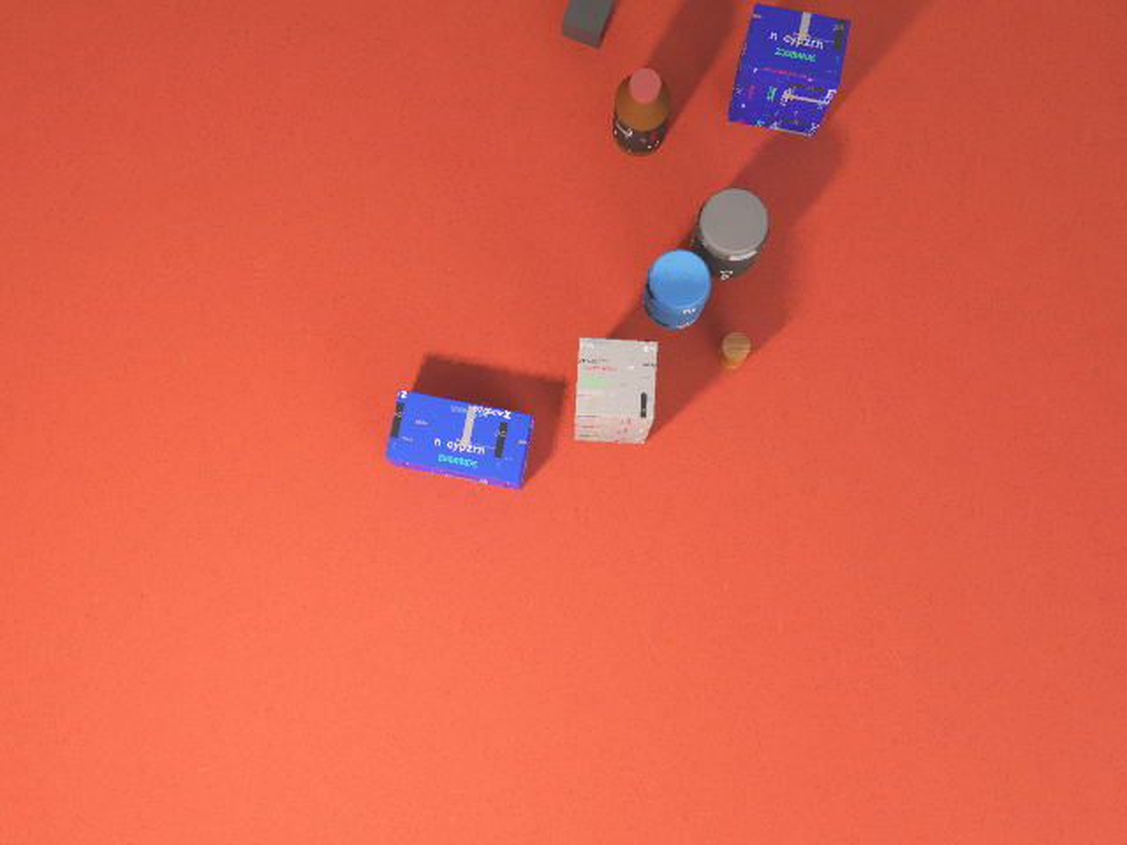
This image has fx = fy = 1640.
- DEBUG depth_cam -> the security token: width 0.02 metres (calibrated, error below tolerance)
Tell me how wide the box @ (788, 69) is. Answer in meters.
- approximately 0.1 metres
